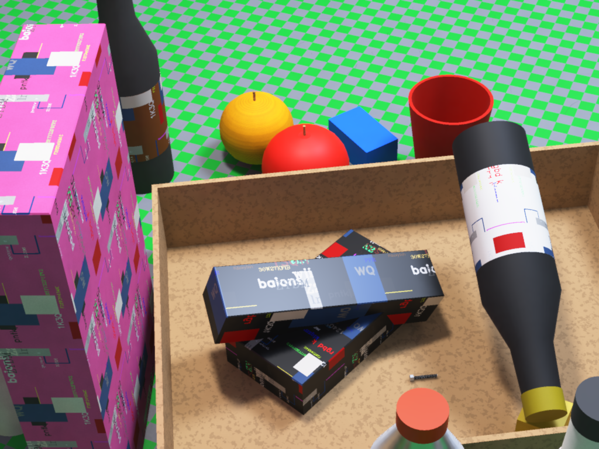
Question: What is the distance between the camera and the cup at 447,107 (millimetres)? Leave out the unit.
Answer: 1018

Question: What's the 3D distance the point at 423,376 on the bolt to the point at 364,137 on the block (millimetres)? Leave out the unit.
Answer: 280

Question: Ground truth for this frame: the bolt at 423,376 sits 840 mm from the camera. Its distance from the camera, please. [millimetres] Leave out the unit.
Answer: 840

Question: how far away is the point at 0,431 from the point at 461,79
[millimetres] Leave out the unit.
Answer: 514

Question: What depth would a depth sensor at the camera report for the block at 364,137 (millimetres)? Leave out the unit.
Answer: 1027

